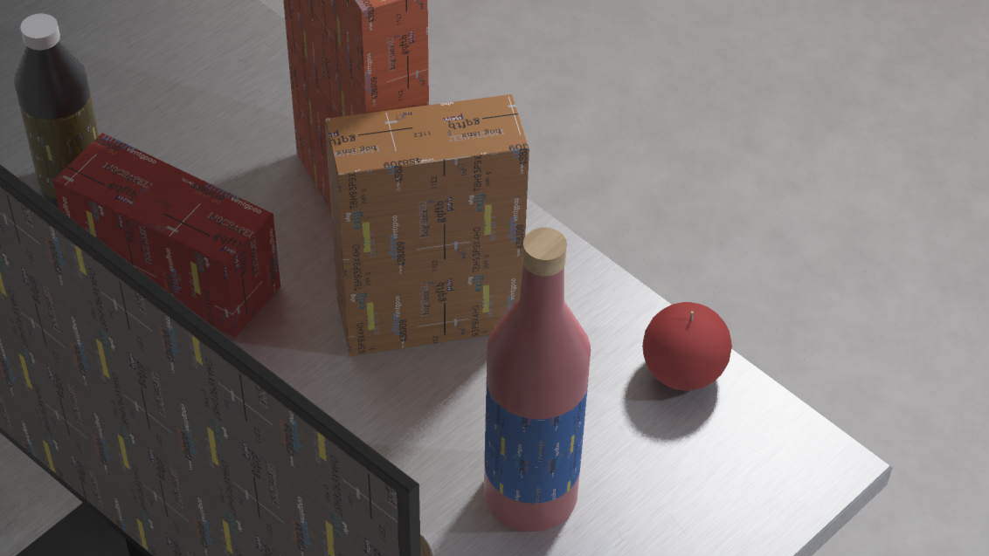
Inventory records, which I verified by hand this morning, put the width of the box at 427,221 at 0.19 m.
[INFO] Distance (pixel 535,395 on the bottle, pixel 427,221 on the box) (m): 0.26
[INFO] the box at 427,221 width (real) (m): 0.19
